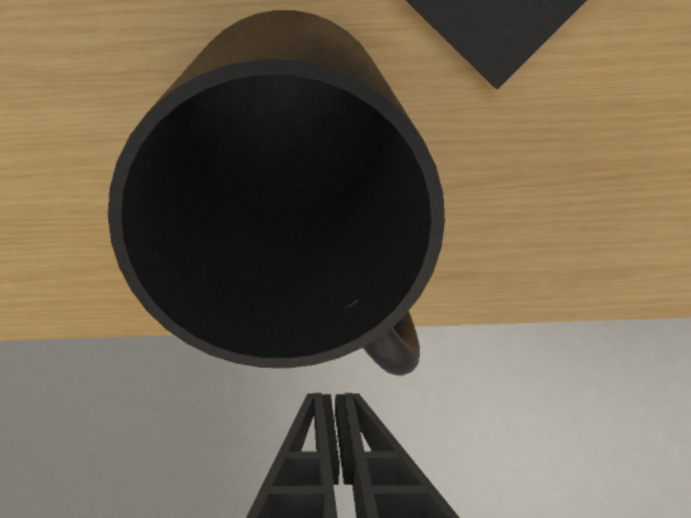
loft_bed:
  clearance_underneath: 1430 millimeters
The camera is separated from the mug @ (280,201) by 240 millimeters.
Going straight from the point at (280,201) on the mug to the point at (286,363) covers 97 millimeters.
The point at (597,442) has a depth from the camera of 313 millimeters.
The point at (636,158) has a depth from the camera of 246 millimeters.
